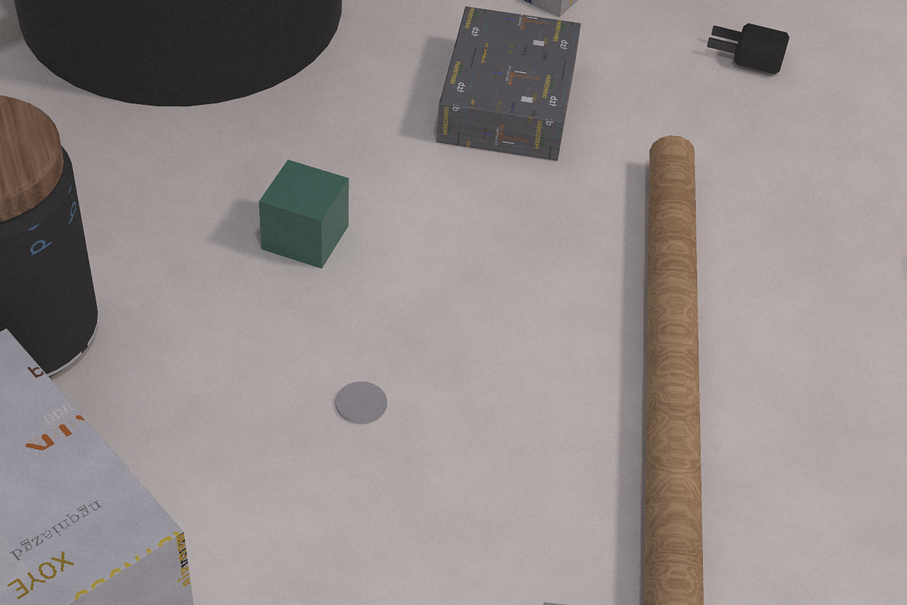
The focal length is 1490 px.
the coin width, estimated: 24 mm
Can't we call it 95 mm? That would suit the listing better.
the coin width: 24 mm
